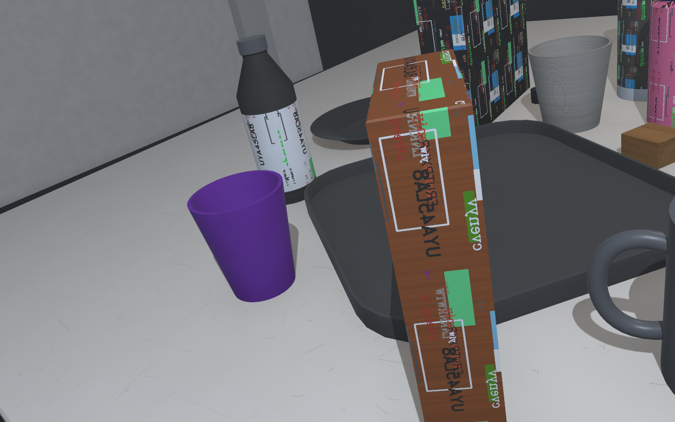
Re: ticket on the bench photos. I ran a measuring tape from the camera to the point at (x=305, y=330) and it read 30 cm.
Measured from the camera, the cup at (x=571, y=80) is 43.2 cm away.
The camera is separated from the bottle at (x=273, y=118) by 42 cm.
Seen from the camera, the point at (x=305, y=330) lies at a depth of 30 cm.
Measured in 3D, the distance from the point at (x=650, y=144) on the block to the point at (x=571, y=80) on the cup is 8.8 cm.
